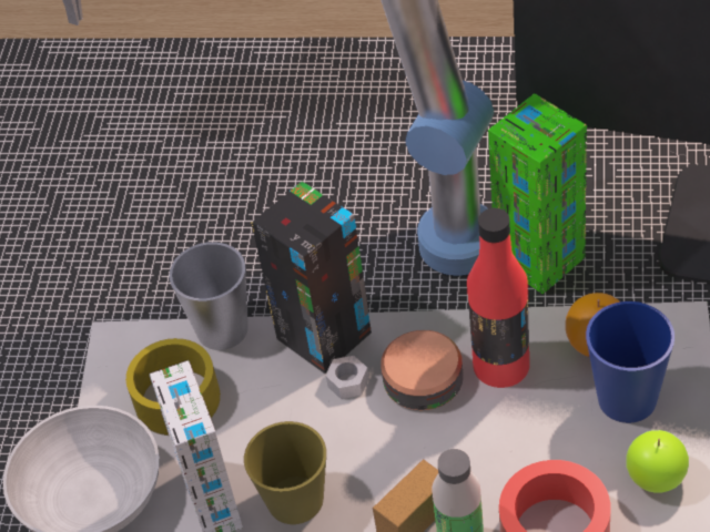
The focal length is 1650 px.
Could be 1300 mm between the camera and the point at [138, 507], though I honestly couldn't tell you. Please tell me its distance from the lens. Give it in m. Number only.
1.61
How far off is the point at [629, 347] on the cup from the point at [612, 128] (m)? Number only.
0.25
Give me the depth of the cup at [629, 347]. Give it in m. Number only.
1.69
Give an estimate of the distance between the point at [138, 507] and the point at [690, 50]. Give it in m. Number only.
0.71
